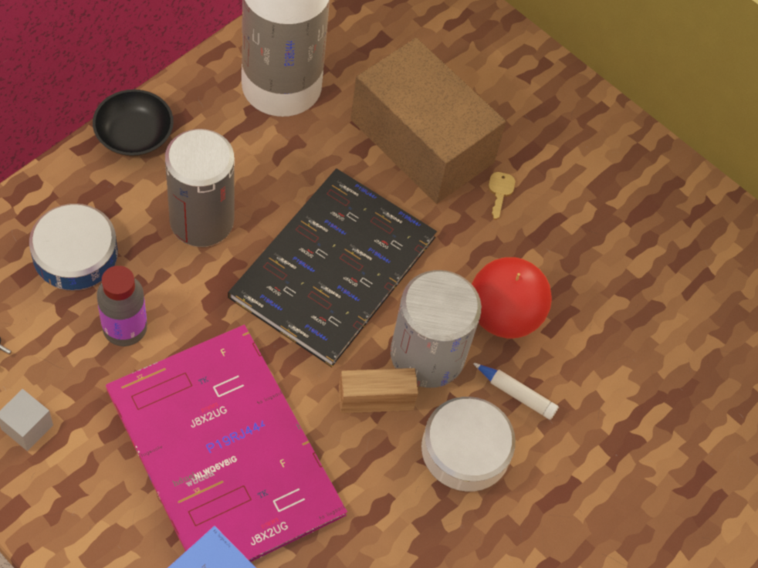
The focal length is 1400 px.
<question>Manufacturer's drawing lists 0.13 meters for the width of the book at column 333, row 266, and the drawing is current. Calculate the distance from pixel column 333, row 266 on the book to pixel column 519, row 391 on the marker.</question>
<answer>0.23 meters.</answer>
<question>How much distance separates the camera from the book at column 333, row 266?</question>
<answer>1.42 meters.</answer>
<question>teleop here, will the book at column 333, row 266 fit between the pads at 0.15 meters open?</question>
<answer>Yes.</answer>
